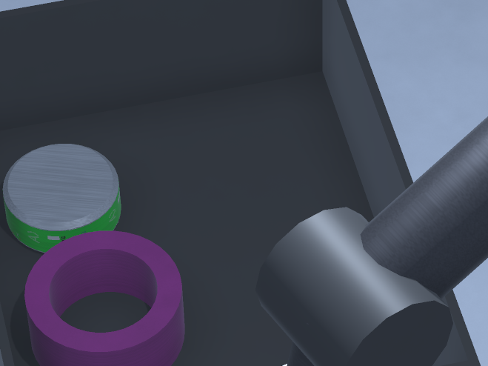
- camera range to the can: 1.91 meters.
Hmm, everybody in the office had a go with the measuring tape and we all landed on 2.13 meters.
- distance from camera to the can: 2.13 meters.
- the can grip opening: 0.1 meters.
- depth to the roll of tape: 2.1 meters.
